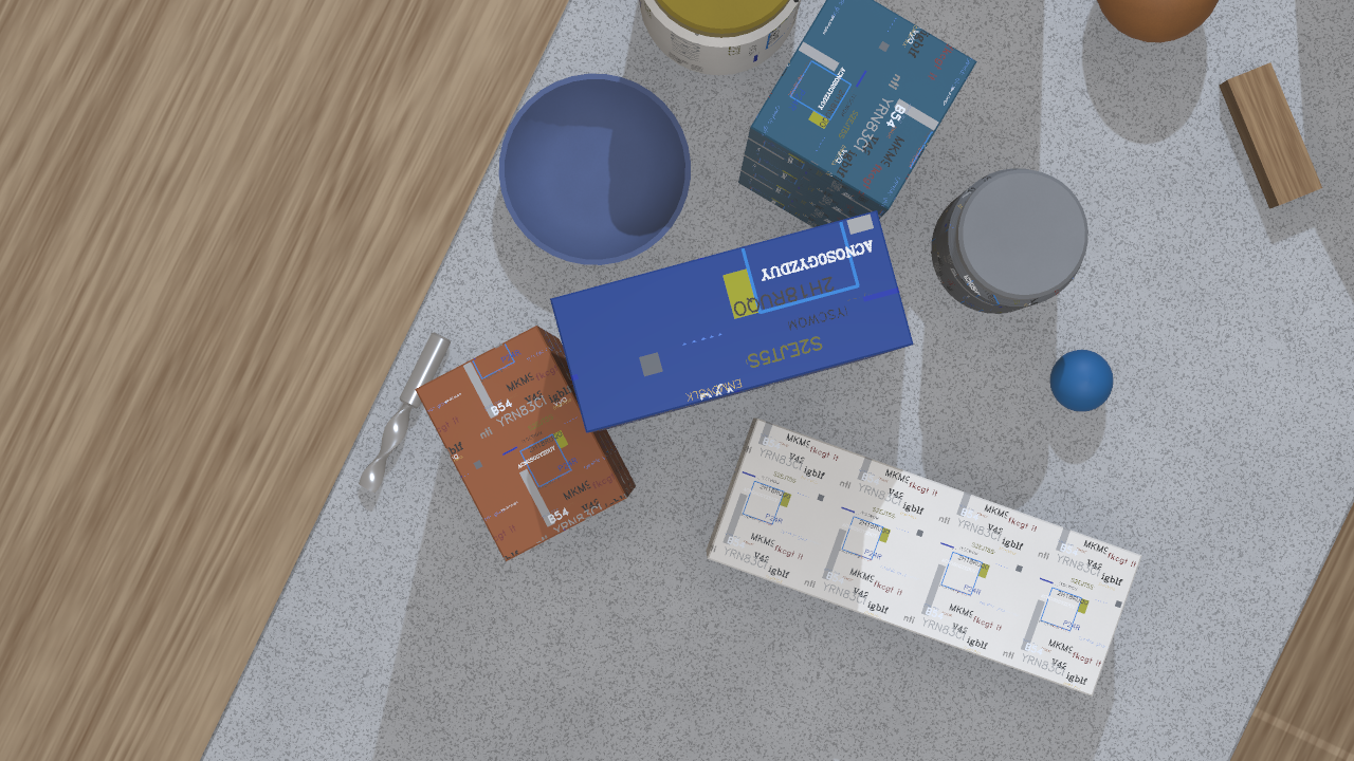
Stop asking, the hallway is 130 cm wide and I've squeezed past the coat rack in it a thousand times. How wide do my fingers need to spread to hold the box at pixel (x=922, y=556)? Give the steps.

Distance from the camera ~ 103.3 cm
Edge pixels: (898, 625), (948, 486)
Size in pixels = sqrt((948 - 898)**2 + (625 - 486)**2) = 148 px
Focal length ~ 2020 px
Actual size = distance from the camera * size in pixels / focal length = 103.3 * 148 / 2020 = 7.6 cm
